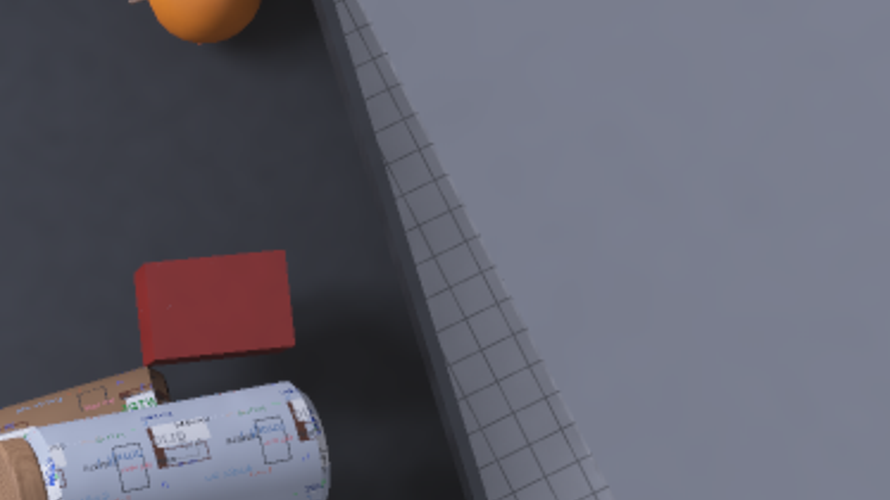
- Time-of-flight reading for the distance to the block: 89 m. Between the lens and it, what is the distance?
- About 1.45 m, going by the photo. Is 89 m a typo?
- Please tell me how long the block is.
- ~0.07 m
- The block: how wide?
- ~0.05 m
